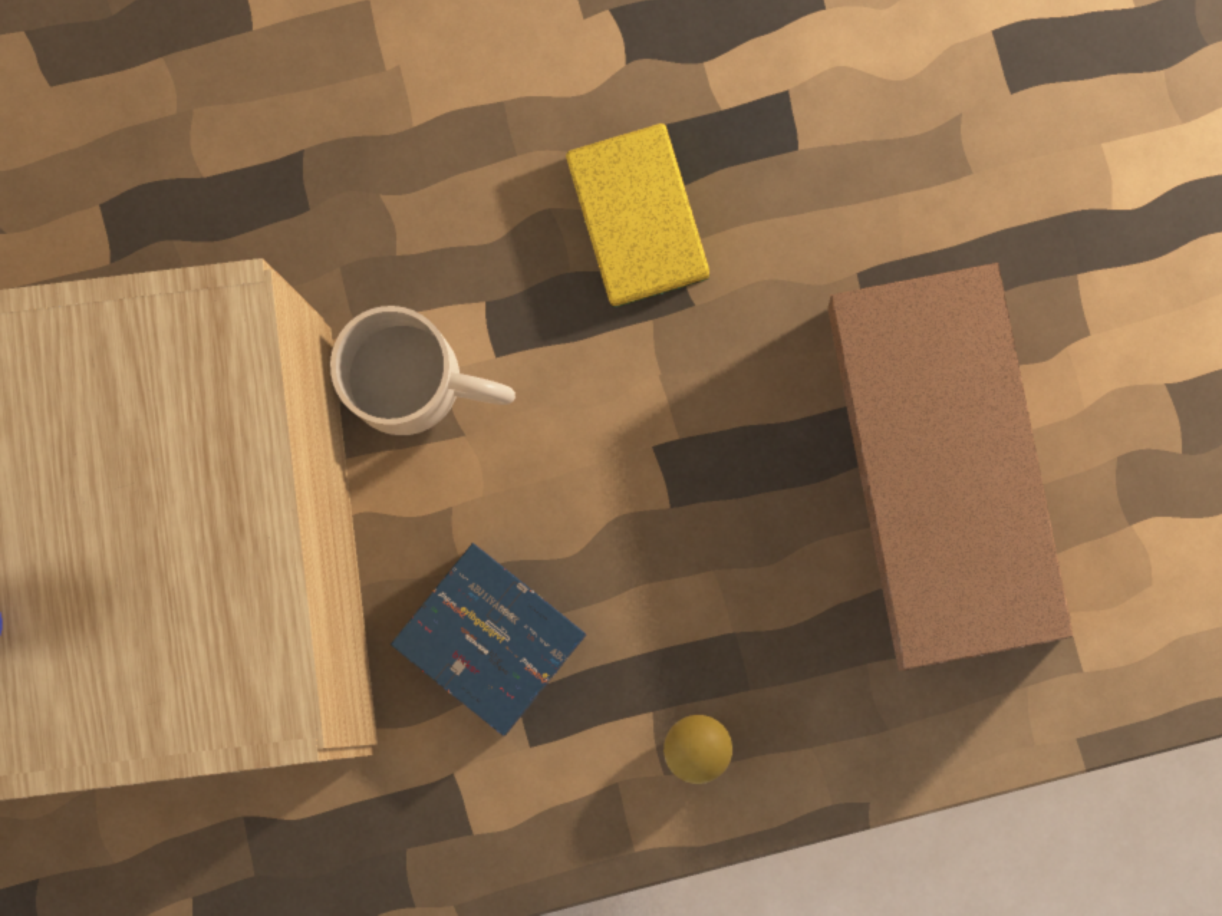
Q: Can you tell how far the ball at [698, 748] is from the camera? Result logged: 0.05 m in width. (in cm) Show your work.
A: Real span = 5.0 cm, as given
Endpoints: (664, 749), (731, 749)
Apparent span = 731 - 664 = 67 px
Focal length ≈ 3860 px
Depth = focal length × real span / apparent span = 3860 × 5.0 / 67 = 288.1 cm
